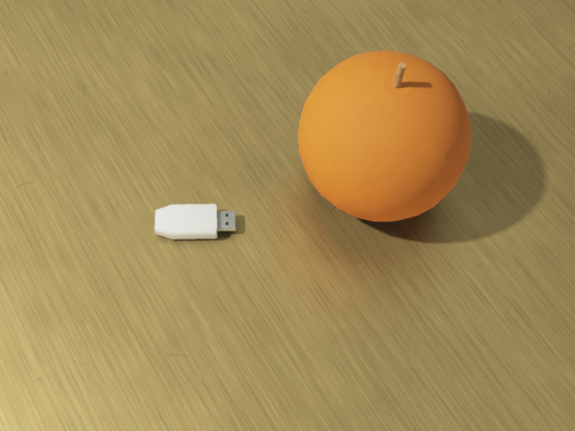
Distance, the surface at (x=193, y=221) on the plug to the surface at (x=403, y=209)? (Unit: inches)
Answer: 3 inches.
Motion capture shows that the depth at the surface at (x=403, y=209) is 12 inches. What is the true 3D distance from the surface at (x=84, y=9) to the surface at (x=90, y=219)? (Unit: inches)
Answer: 4.3 inches.
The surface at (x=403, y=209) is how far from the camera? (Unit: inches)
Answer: 12 inches.
